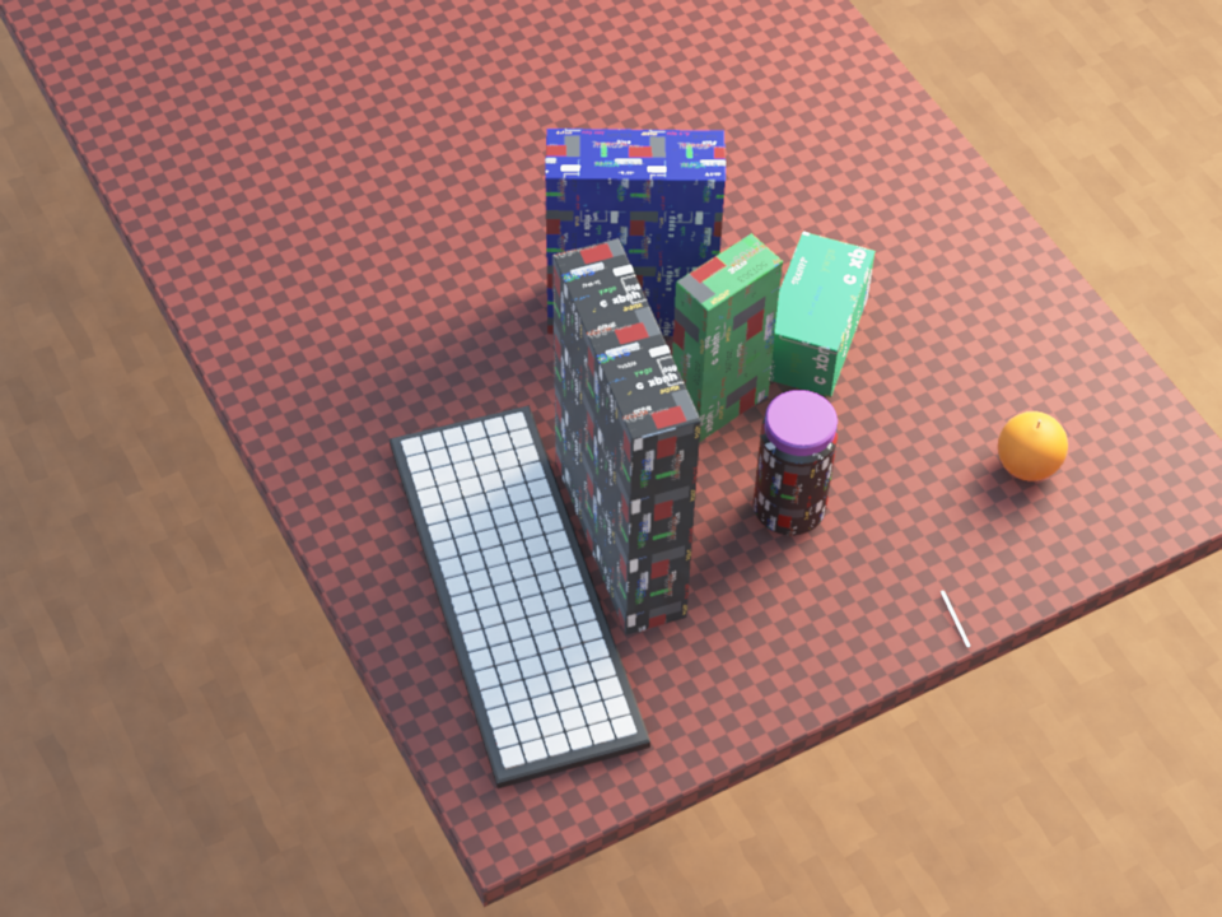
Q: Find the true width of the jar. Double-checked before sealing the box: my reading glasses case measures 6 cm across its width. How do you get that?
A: Distance from the camera ≈ 194.2 cm
Edges: (757, 458), (832, 467)
Apparent span = √((832 - 757)² + (467 - 458)²) = 76 px
Focal length ≈ 2310 px
Physical span = distance from the camera × apparent span / focal length = 194.2 × 76 / 2310 = 6.4 cm
